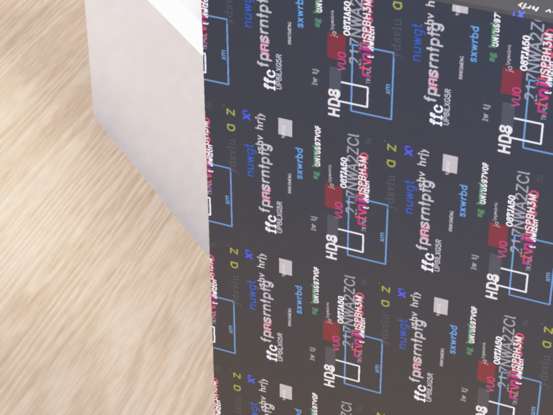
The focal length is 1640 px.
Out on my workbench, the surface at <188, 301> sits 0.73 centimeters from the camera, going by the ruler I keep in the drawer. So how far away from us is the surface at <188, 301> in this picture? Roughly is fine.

Roughly 83 centimeters. The 0.73 centimeters figure must have the wrong number or unit.

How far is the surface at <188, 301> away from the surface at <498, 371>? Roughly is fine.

roughly 34 centimeters

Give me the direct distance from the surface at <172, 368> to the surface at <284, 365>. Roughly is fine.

roughly 25 centimeters

